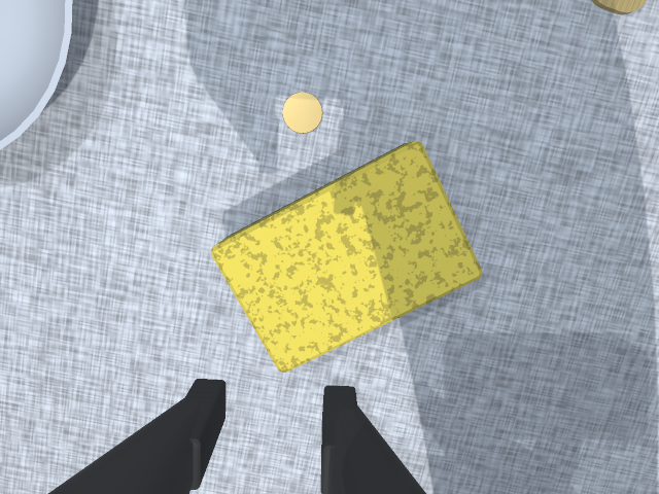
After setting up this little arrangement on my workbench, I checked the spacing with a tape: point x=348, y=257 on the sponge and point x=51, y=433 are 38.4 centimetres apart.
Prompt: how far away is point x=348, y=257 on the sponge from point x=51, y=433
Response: 38.4 centimetres

